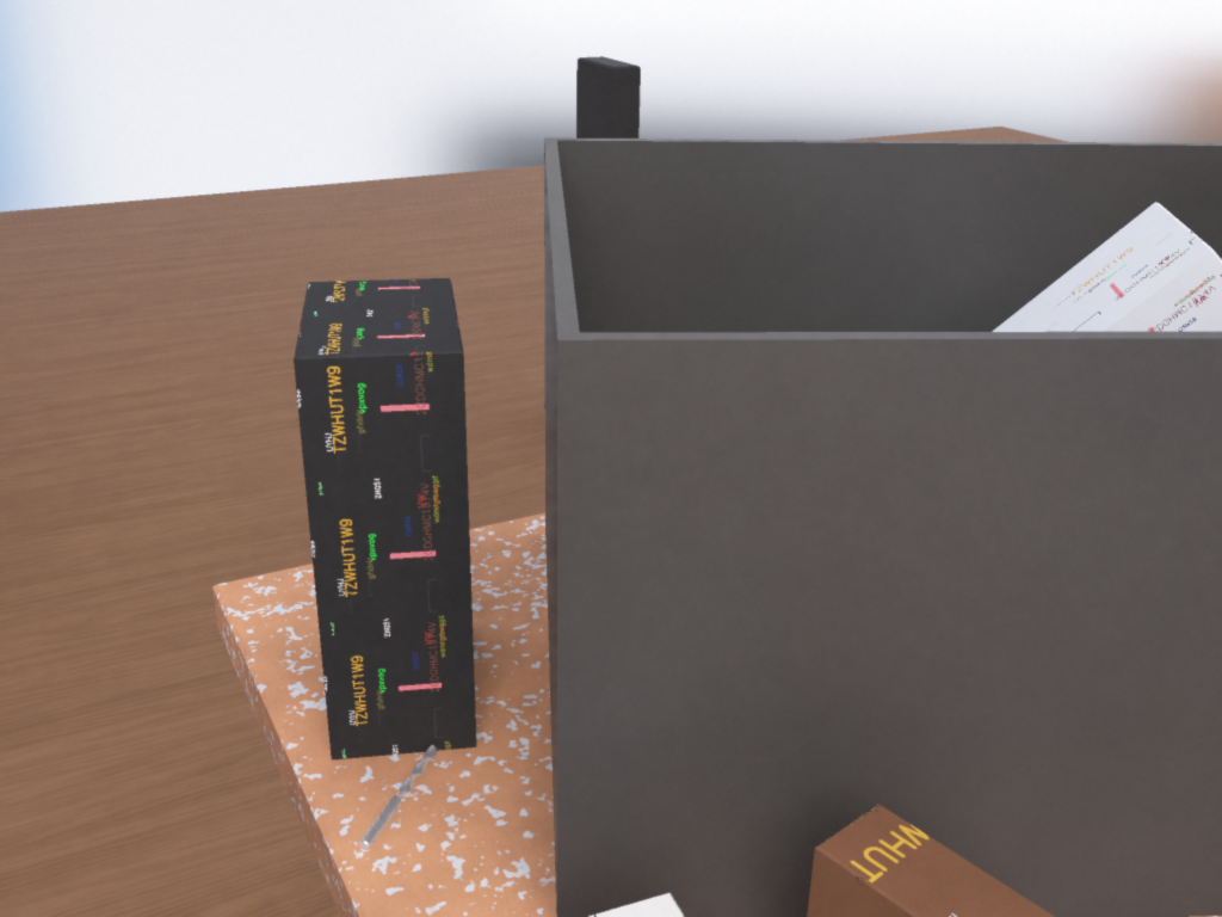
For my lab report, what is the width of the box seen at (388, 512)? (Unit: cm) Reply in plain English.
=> Close to 6cm.
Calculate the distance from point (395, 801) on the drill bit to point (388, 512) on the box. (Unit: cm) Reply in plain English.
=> It's about 11.6cm.
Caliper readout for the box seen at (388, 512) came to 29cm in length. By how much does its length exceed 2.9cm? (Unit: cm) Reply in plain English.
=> Going by the figure you gave, it's 26.1cm.
